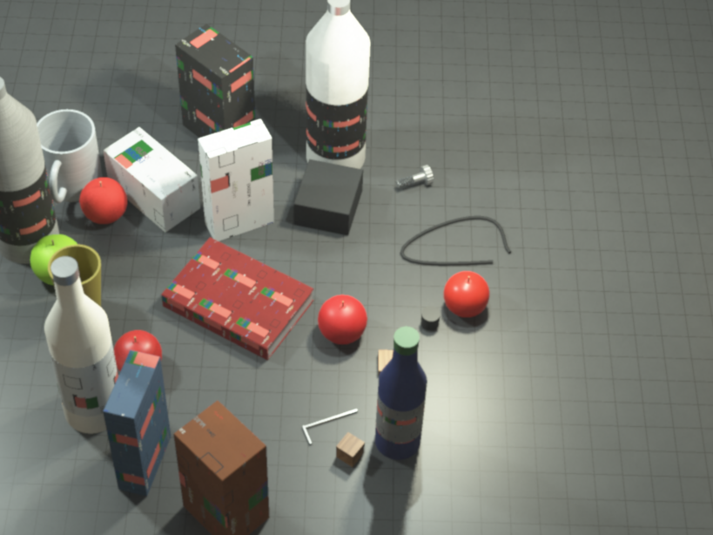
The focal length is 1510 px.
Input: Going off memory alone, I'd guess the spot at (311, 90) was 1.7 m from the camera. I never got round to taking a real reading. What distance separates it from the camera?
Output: roughly 2.12 m
